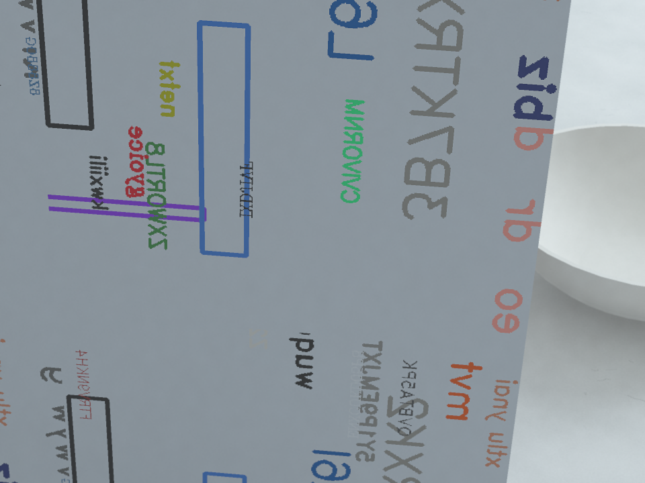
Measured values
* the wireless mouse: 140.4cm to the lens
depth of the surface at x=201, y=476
53.9cm
